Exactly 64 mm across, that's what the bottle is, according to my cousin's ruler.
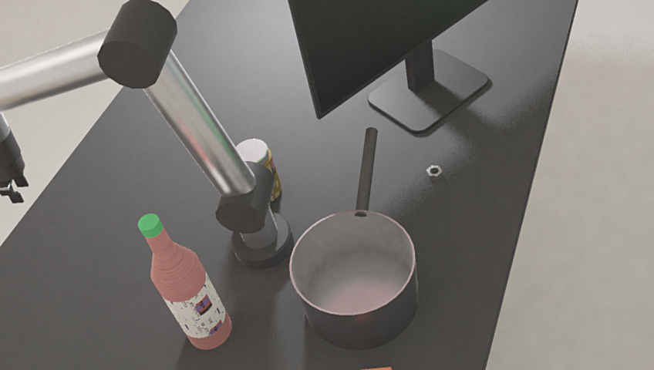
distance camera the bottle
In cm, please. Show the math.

Real span = 6.4 cm (from the question)
Endpoints: (160, 292), (203, 269)
Span in the image = sqrt((203 - 160)^2 + (292 - 269)^2) = 49 px
Focal length ≈ 720 px
Distance from the camera = focal length * real span / span in the image = 720 * 6.4 / 49 = 94.0 cm
